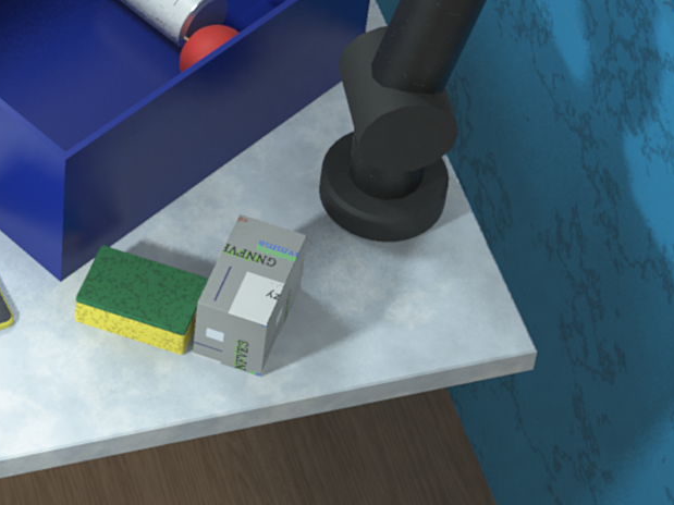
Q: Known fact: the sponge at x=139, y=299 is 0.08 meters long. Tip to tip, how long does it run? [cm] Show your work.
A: Real span ≈ 8.0 cm (as stated)
No estimate is needed, so the answer is 8.0 cm.
